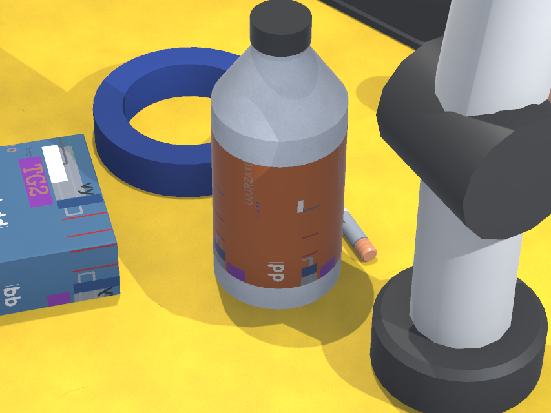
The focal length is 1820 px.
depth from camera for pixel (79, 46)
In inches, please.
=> 44.5
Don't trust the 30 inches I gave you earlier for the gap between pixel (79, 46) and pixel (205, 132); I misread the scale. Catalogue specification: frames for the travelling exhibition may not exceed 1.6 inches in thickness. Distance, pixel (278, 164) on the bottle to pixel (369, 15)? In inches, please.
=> 11
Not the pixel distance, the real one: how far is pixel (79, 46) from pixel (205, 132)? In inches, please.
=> 4.6
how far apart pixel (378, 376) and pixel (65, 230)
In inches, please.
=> 7
